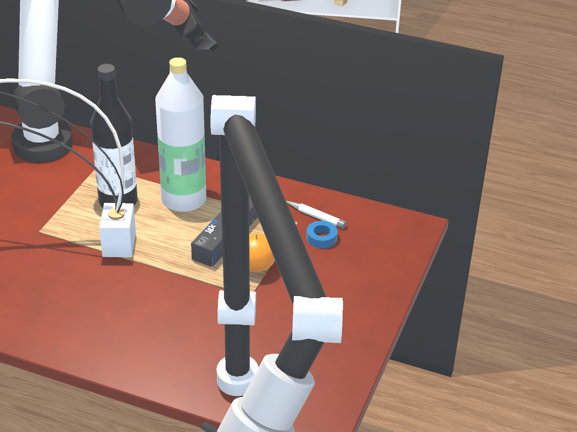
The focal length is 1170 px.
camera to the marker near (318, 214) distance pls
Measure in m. 2.24 m
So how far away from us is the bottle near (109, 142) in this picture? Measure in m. 2.14 m
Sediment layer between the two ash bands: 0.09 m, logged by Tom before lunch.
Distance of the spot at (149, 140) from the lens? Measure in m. 2.81 m
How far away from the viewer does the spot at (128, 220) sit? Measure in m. 2.11 m
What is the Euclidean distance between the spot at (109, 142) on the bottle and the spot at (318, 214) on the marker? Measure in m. 0.42 m
